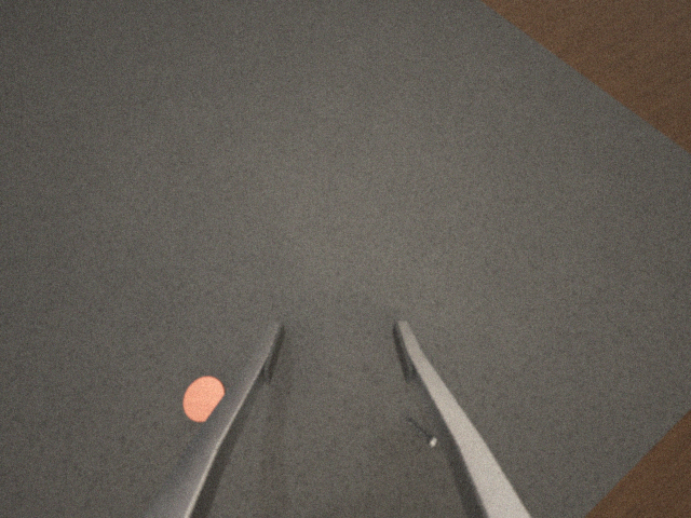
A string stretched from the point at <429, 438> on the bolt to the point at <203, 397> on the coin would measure 5.3 inches.
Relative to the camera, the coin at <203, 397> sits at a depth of 5.8 inches.
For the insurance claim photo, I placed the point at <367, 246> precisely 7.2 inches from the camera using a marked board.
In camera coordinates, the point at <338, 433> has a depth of 5.6 inches.
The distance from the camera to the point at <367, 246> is 7.2 inches.
